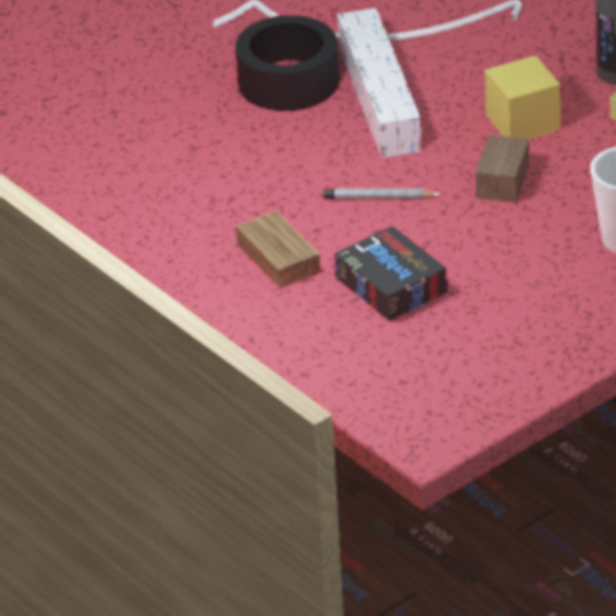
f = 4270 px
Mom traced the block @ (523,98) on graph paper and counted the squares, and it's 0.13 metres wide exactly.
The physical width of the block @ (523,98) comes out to 0.13 metres.
